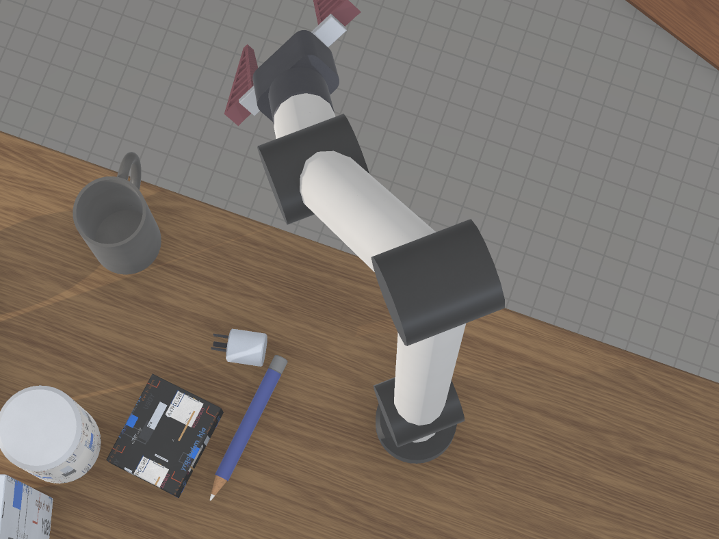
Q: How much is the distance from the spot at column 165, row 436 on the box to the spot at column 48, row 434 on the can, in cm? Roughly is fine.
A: 12 cm
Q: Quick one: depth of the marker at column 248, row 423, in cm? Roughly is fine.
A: 154 cm
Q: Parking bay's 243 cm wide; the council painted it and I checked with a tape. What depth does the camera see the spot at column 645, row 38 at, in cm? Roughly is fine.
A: 249 cm
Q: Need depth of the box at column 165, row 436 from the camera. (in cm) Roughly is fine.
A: 152 cm
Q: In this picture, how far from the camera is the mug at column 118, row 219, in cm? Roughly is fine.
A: 160 cm
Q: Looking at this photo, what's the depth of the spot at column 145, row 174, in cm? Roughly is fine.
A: 245 cm
